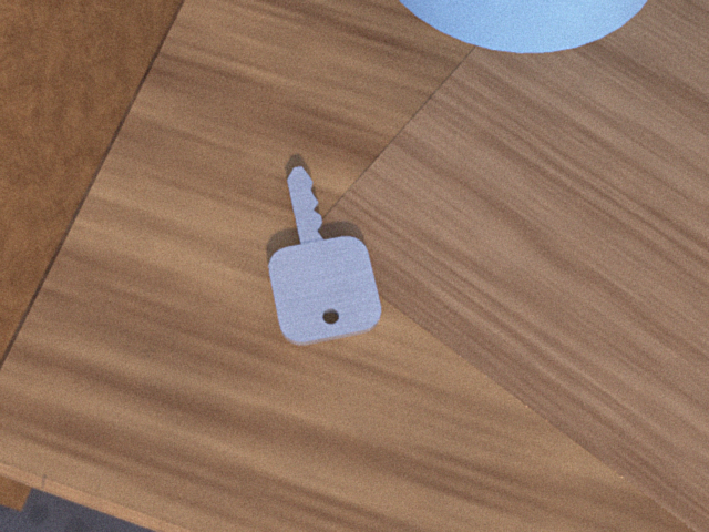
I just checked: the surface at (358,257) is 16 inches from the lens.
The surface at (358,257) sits 16 inches from the camera.
